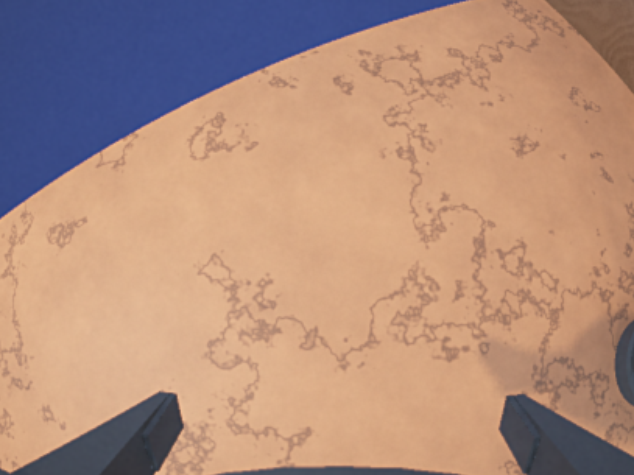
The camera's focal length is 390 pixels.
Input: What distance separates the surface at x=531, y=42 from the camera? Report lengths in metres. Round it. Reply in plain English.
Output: 0.38 m or so.
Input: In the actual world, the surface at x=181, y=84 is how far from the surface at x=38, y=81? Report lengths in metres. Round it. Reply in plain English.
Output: My estimate is 0.92 m.
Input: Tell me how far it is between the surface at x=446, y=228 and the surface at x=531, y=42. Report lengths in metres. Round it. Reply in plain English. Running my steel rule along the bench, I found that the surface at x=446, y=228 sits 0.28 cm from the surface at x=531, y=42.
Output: 0.28 cm can't be right. It looks like about 0.28 m.
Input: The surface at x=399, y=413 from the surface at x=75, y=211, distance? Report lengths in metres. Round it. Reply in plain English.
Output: Roughly 0.33 m in a straight line.
